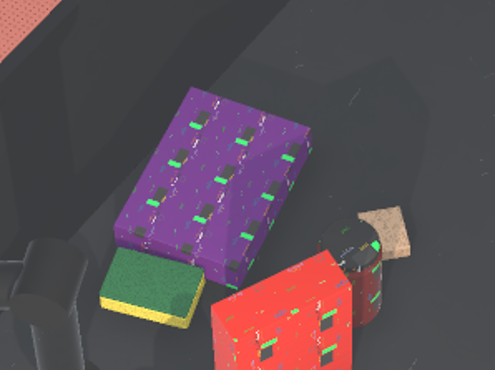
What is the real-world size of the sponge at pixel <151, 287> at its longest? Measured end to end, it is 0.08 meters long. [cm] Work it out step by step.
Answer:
True span = 8.0 cm (from the question)
There's nothing to calculate: the length is 8.0 cm.
